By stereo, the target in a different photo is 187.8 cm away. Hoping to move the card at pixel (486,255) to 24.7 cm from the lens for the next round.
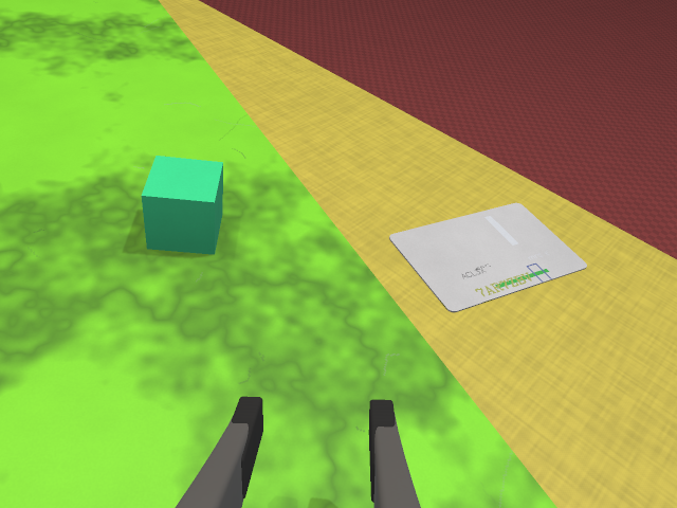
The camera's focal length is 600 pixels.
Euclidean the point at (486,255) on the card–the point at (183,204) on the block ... 14.4 cm
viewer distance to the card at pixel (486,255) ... 29.2 cm
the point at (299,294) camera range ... 25.5 cm
